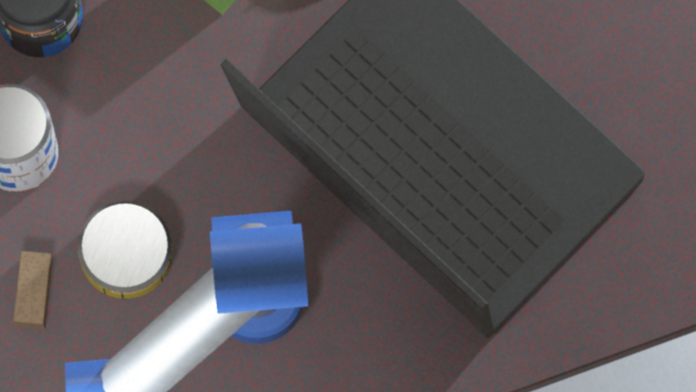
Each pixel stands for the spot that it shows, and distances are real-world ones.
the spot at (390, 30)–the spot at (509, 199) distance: 0.6 feet
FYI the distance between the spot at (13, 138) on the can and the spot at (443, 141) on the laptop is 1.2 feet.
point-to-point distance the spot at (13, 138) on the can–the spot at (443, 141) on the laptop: 1.2 feet
